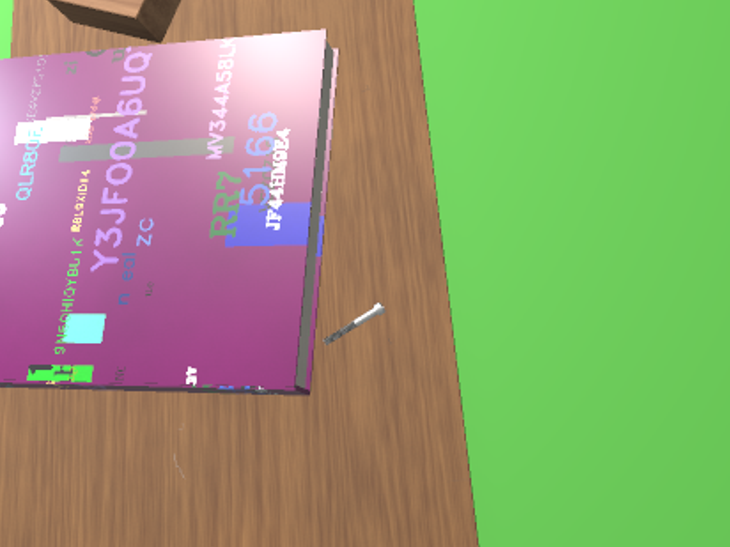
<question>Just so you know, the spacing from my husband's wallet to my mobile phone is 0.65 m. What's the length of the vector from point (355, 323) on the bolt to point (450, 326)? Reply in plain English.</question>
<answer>Close to 0.038 m.</answer>
